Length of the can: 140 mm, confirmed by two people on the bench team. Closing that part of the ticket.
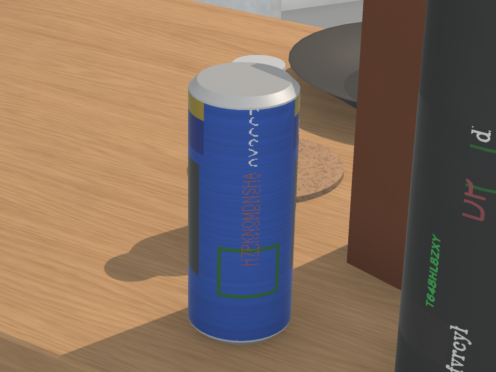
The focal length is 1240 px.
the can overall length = 140 mm
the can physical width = 52 mm
